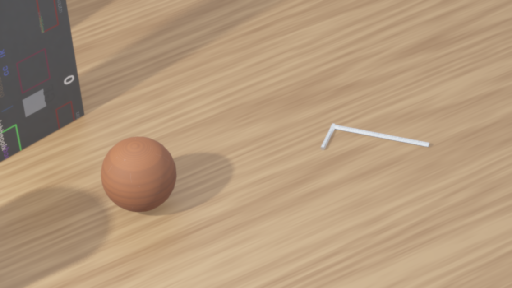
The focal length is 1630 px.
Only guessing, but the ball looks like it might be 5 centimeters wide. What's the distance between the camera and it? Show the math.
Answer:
True span ≈ 5.6 cm
Endpoints: (112, 147), (165, 201)
Apparent span = √((165 - 112)² + (201 - 147)²) = 76 px
Depth = focal length · true span / apparent span = 1630 · 5.6 / 76 = 120.1 cm
